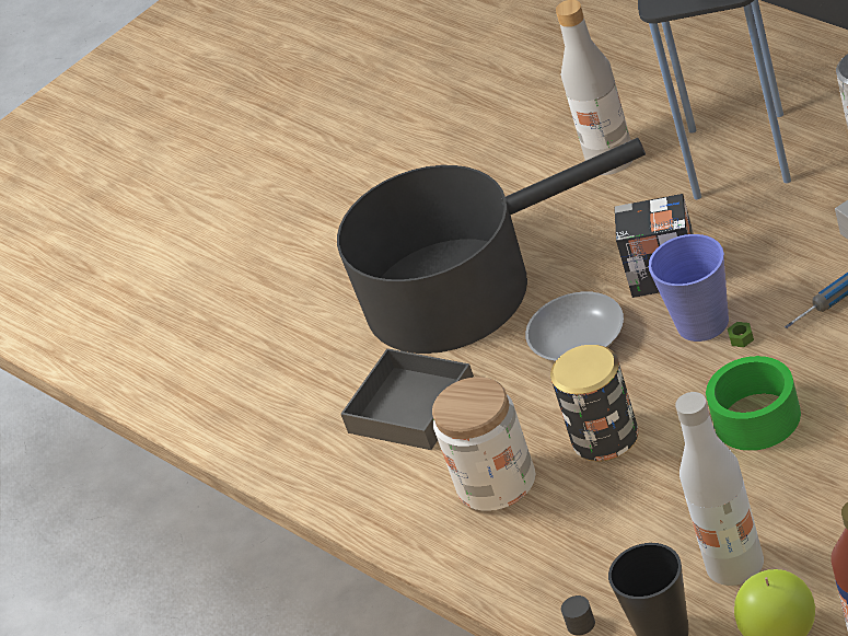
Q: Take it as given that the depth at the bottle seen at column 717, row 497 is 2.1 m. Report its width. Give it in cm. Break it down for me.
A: Distance from the camera ≈ 210.0 cm, as given
Edges: (684, 496), (742, 480)
Size in the image = √((742 − 684)² + (496 − 480)²) = 60 px
Focal length ≈ 2810 px
Physical size = distance from the camera × size in the image ÷ focal length = 210.0 × 60 ÷ 2810 = 4.5 cm
